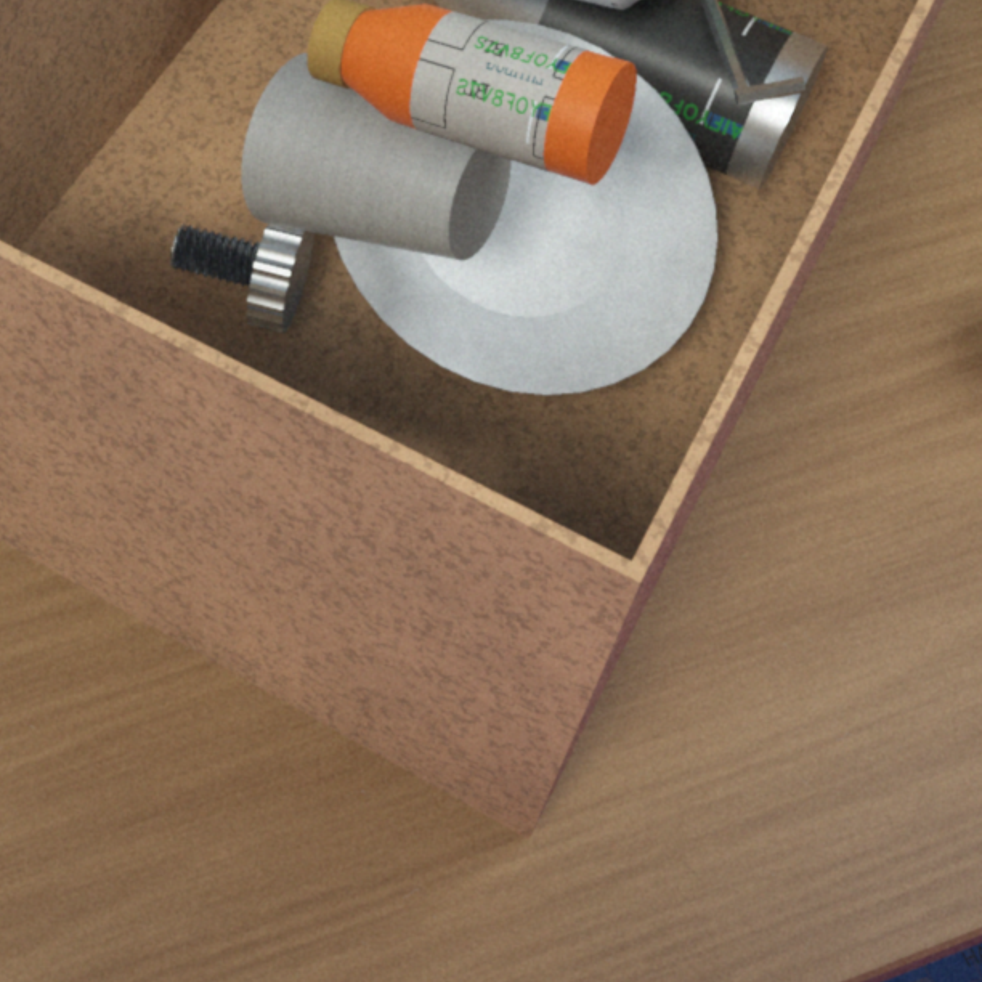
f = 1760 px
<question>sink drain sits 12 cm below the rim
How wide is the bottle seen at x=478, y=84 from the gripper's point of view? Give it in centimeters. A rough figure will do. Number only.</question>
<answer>4</answer>
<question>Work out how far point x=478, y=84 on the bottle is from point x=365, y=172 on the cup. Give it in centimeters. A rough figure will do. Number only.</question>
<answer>6</answer>
